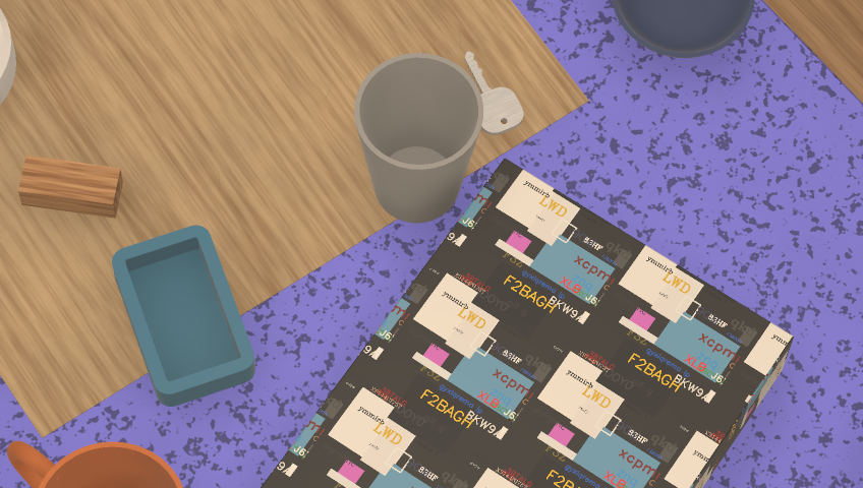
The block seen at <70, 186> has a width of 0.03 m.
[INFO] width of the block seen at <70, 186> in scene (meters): 0.03
